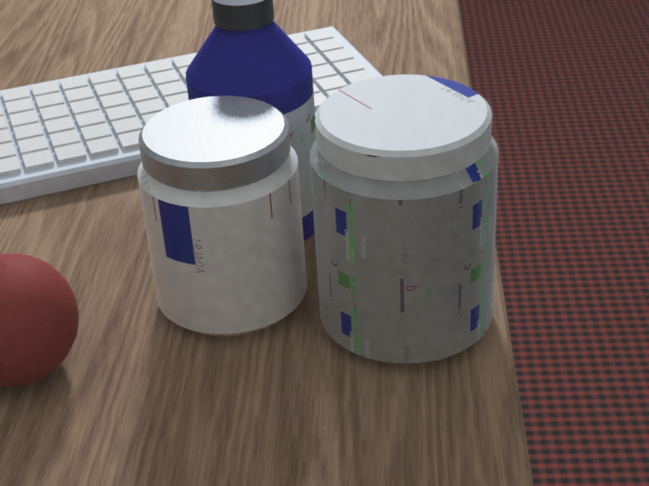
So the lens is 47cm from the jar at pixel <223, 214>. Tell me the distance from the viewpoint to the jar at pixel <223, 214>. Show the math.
Depth = 47.0 cm (as stated)
So the depth is 47.0 cm.
